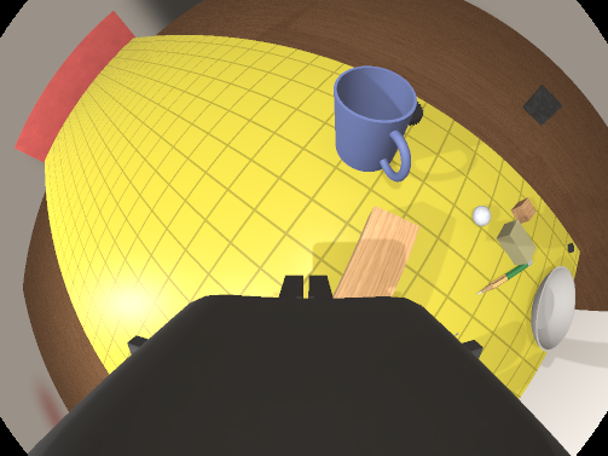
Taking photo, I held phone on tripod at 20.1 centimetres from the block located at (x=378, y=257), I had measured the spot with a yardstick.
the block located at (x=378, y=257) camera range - 20.1 centimetres
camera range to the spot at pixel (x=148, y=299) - 27.2 centimetres
